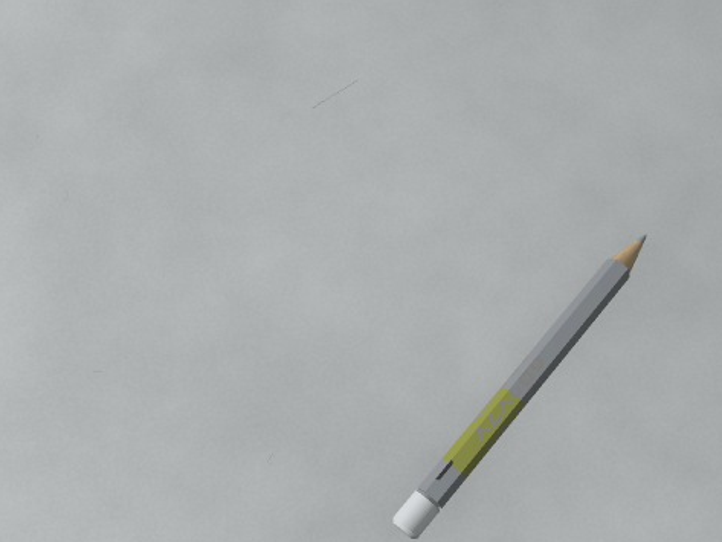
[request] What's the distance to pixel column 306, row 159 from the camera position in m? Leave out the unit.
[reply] 0.252
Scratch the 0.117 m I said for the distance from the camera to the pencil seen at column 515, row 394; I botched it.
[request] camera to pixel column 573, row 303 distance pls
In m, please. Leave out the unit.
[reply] 0.235
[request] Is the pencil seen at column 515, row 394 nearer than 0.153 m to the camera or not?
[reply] no
